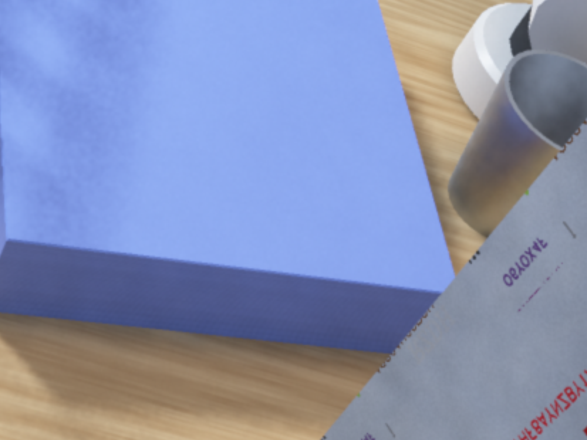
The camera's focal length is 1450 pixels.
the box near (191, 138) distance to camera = 70 cm
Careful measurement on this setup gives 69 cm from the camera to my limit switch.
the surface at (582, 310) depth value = 44 cm
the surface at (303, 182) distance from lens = 71 cm
